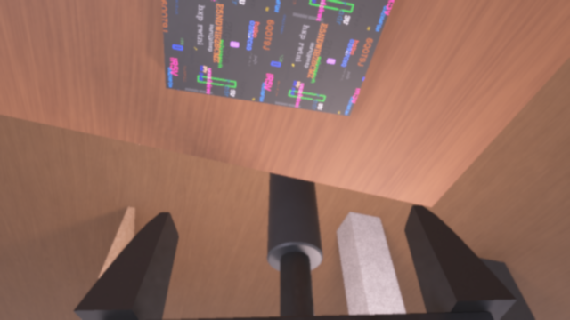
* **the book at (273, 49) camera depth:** 32cm
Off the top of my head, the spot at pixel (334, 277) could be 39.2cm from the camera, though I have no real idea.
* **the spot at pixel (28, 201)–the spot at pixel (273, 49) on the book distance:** 179.7cm
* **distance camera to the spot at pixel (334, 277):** 213.9cm
